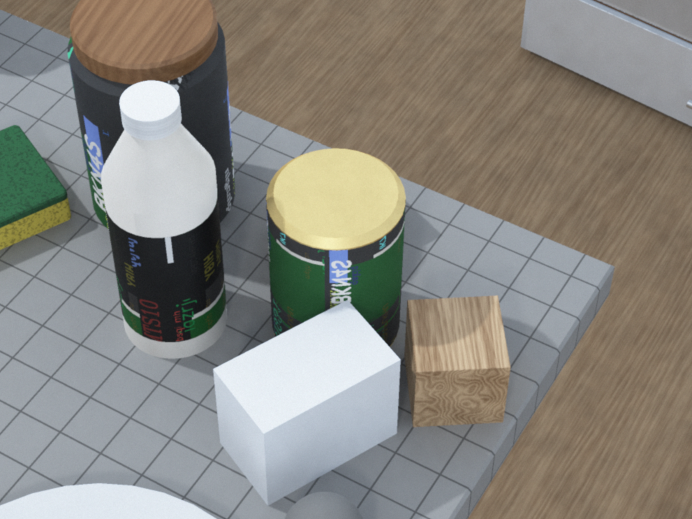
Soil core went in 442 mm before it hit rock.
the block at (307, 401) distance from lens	789 mm
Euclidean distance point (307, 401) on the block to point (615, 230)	1414 mm
